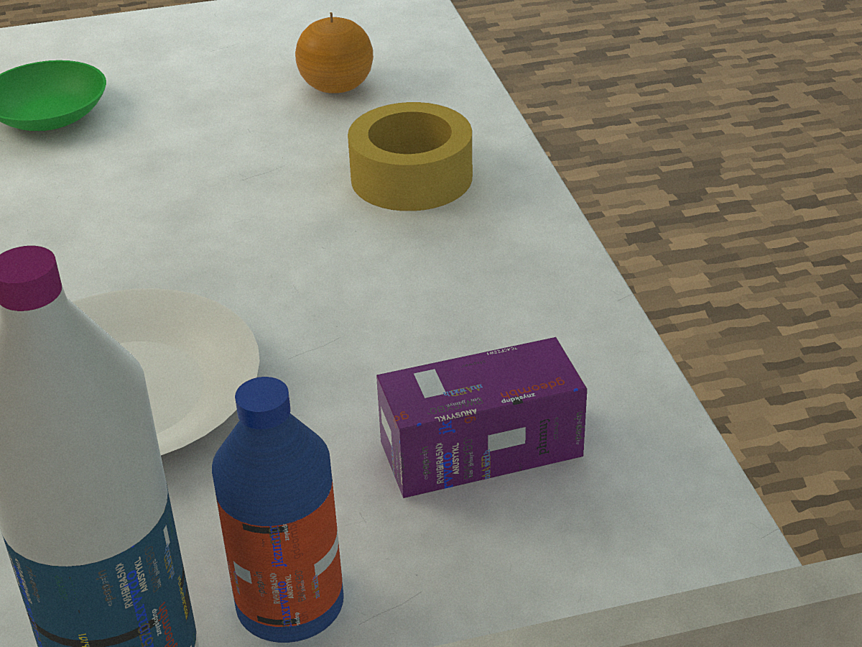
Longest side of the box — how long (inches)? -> 5.8 inches
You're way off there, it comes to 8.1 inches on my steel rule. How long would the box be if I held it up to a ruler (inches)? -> 8.1 inches
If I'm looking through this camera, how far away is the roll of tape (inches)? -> 65.8 inches
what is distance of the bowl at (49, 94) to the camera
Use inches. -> 77.1 inches
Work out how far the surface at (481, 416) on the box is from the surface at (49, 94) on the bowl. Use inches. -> 39.2 inches
